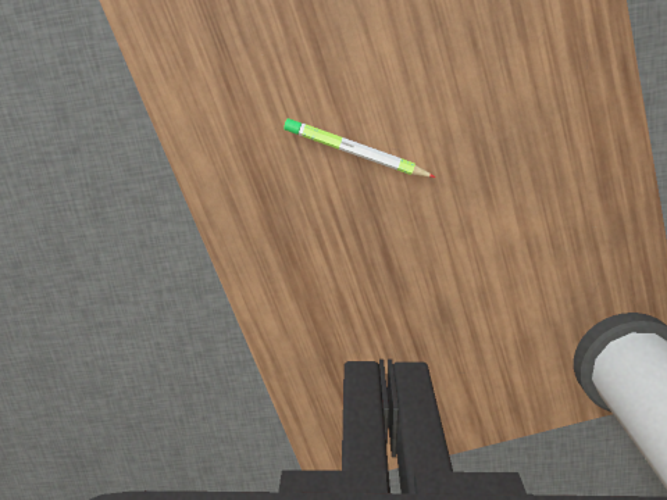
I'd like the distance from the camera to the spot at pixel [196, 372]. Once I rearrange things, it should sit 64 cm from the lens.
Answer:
49.6 cm or so.
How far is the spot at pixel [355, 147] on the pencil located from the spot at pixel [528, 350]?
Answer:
About 23.5 cm apart.
